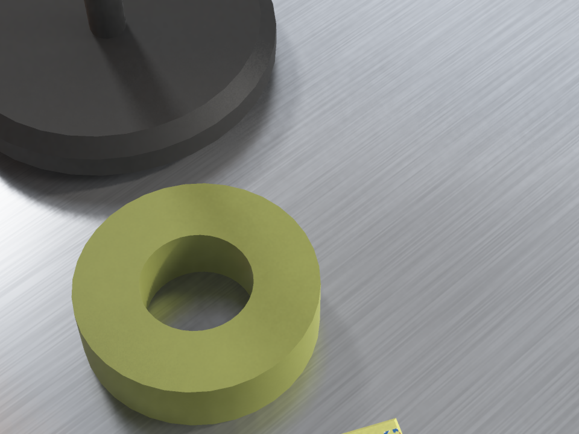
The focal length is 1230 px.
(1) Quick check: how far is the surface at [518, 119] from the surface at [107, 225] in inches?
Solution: 5.5 inches
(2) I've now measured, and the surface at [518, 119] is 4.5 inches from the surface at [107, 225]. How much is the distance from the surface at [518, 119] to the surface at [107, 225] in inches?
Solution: 4.5 inches
